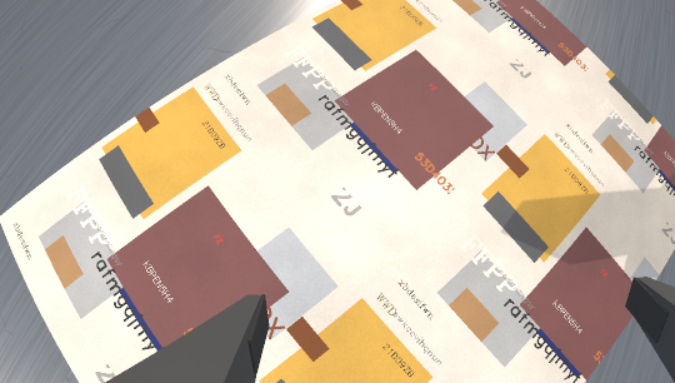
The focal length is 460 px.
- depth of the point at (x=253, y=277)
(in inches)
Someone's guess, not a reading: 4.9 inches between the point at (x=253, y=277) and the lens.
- 6.5 inches
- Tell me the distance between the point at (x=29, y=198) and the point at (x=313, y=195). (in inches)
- 4.9 inches
